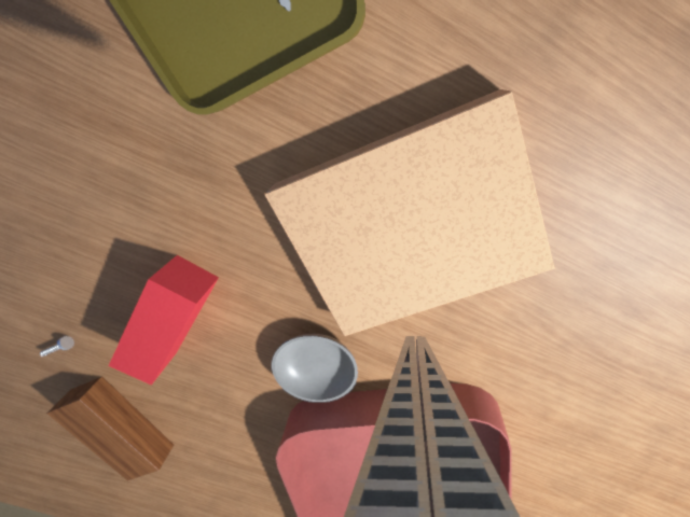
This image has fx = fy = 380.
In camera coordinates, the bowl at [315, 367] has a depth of 17.1 inches.
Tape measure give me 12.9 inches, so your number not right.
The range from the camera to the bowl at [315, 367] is 12.9 inches.
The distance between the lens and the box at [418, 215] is 9.1 inches.
